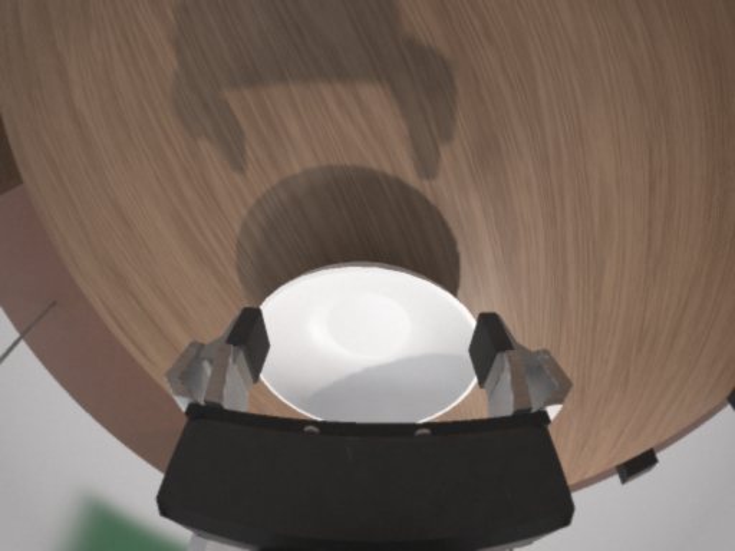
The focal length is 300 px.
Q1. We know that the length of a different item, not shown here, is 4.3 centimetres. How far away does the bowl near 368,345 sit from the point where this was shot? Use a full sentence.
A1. Relative to the camera, the bowl near 368,345 sits at a depth of 25.1 centimetres.

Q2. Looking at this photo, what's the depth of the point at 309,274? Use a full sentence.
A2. The depth of the point at 309,274 is 16.3 centimetres.

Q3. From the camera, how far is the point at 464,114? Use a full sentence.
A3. The point at 464,114 sits 15.7 centimetres from the camera.

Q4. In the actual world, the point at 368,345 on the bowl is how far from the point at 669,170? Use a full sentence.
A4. The point at 368,345 on the bowl and the point at 669,170 are 30.4 centimetres apart.

